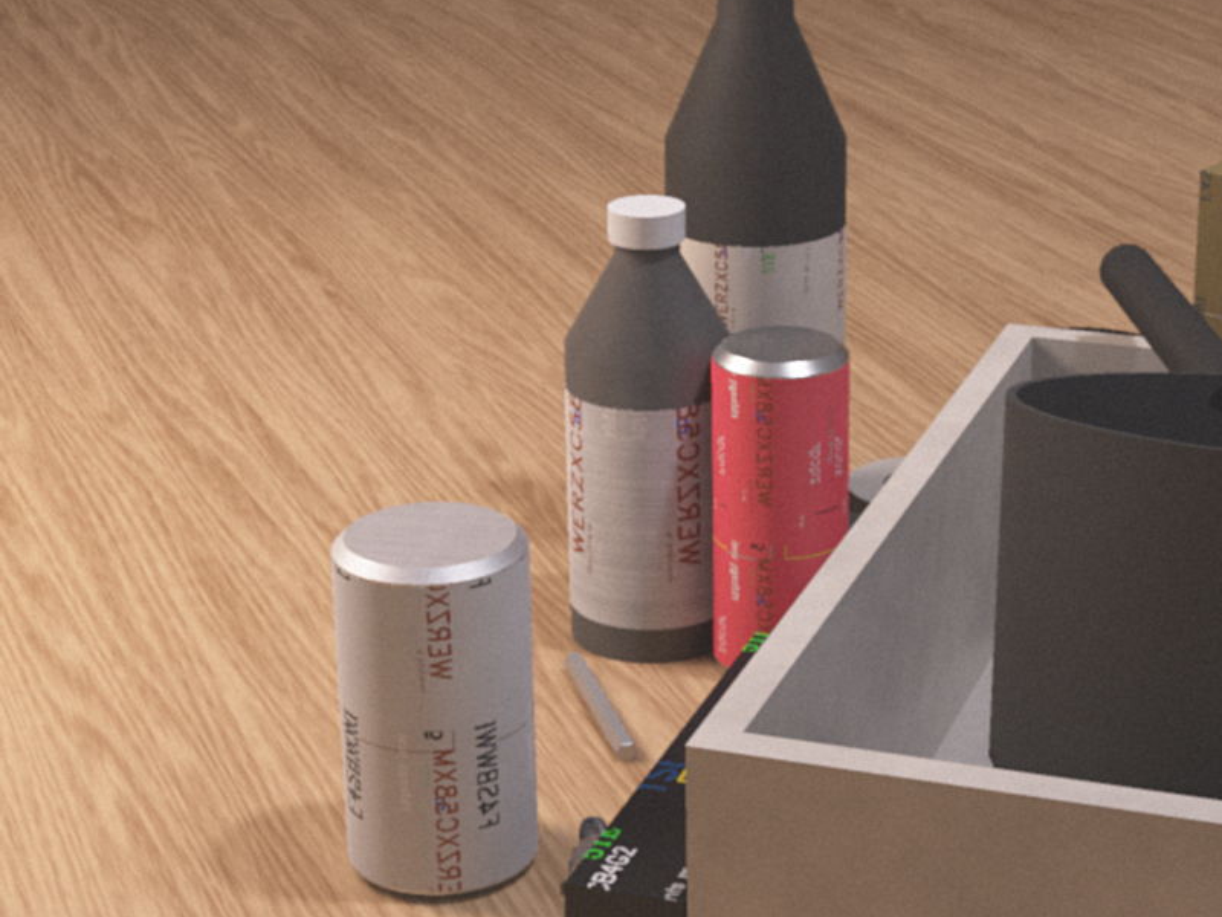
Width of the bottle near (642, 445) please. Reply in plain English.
Close to 2.3 in.
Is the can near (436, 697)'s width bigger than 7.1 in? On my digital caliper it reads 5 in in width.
no
